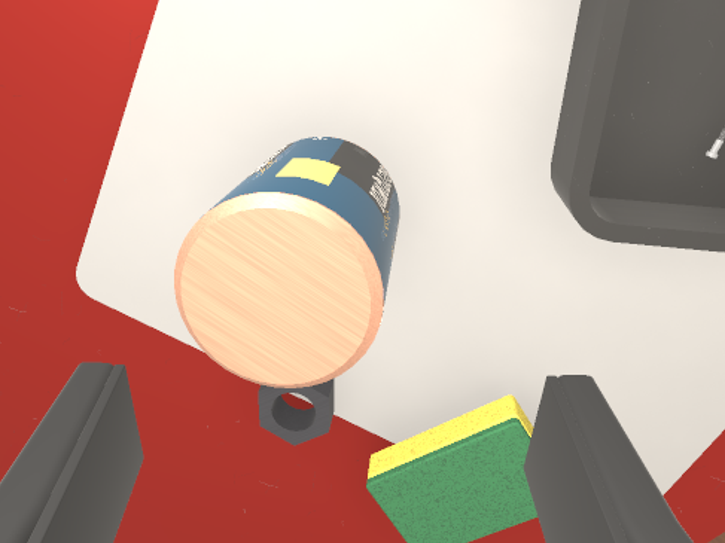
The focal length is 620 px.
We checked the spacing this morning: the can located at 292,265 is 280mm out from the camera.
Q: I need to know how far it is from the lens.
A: The depth at the can located at 292,265 is 280mm.
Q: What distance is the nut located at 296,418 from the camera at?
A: The camera sees the nut located at 296,418 at a depth of 480mm.
